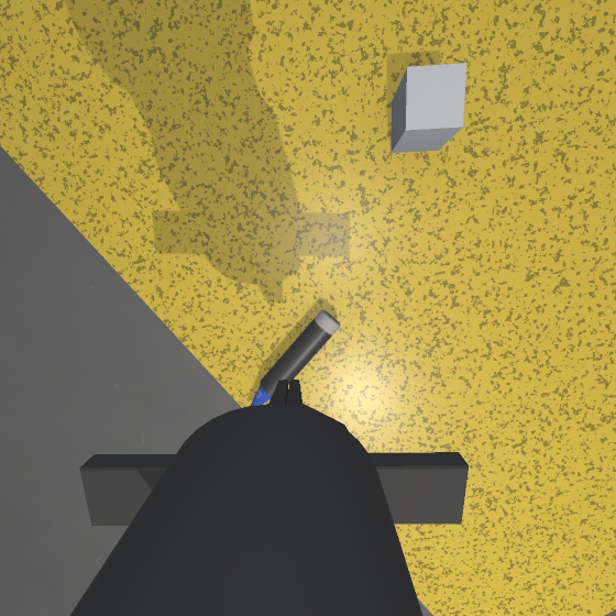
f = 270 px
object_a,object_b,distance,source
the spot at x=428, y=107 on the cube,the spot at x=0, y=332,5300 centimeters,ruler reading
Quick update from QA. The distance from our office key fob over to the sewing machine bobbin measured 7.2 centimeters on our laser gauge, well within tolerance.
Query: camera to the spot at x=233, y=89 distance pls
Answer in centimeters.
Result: roughly 17 centimeters
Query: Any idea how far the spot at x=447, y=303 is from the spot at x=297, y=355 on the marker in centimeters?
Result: roughly 10.9 centimeters
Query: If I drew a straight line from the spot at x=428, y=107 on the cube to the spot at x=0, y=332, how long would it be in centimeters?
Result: Roughly 33 centimeters. The 5300 centimeters figure must have the wrong number or unit.
